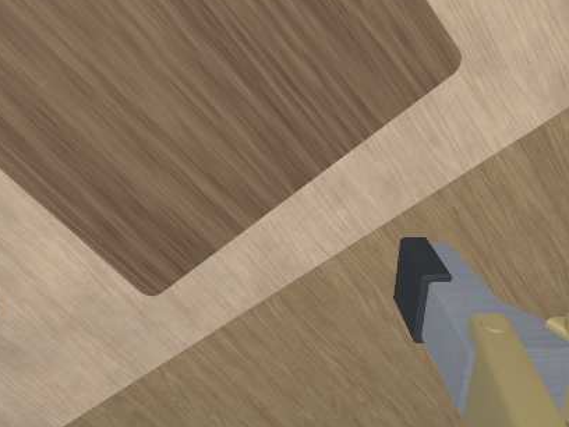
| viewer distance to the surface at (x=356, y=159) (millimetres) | 472 |
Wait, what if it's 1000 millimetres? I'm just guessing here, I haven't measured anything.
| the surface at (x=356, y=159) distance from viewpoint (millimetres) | 472 |
